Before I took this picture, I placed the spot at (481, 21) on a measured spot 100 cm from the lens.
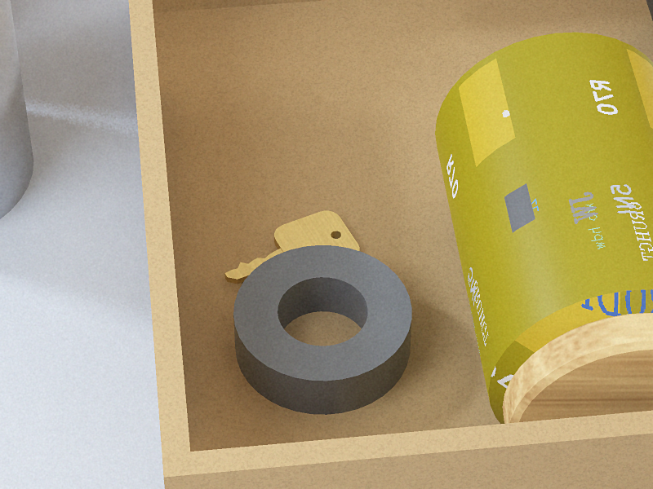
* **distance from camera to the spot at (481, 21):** 100 cm
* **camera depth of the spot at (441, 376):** 85.6 cm
